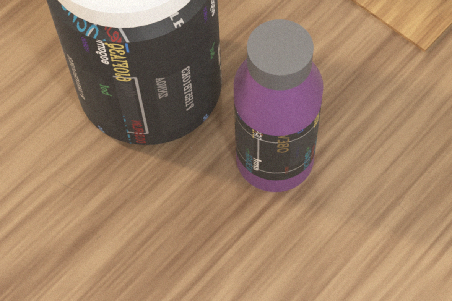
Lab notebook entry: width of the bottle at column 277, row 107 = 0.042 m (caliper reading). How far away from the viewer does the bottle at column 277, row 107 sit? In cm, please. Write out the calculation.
True size = 4.2 cm (given)
Edges: (234, 105), (321, 105)
Size in pixels = 321 - 234 = 87 px
Focal length: about 940 px
Distance = focal length * true size / size in pixels = 940 * 4.2 / 87 = 45.4 cm
